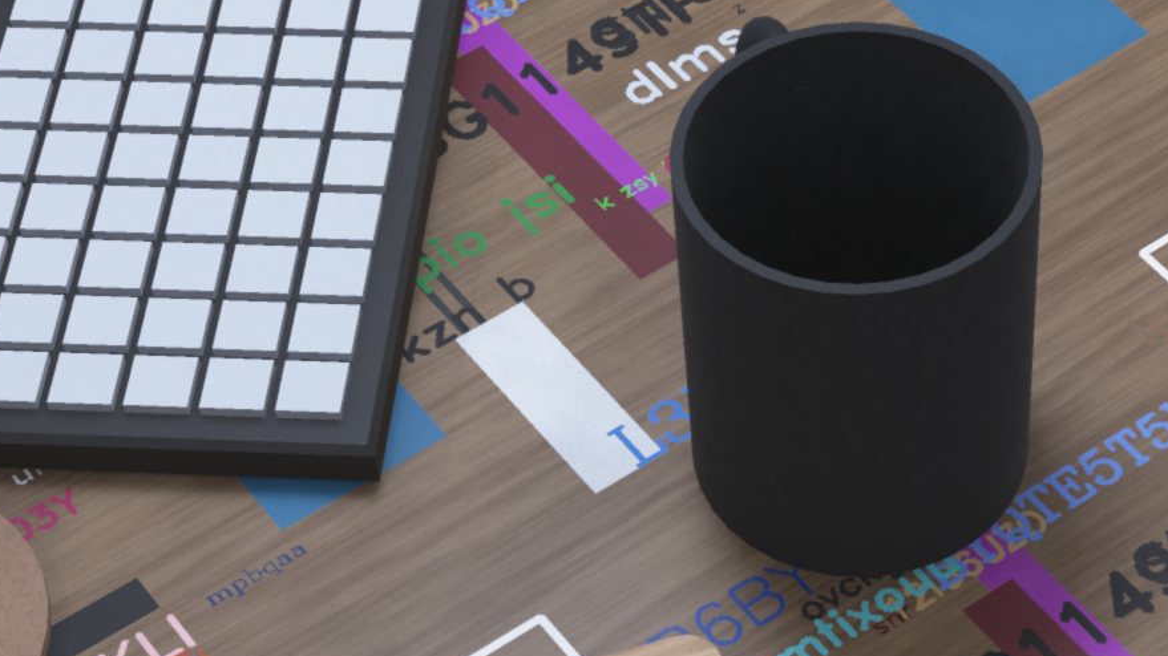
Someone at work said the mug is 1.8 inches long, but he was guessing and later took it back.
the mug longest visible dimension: 5.2 inches
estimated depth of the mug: 29.2 inches
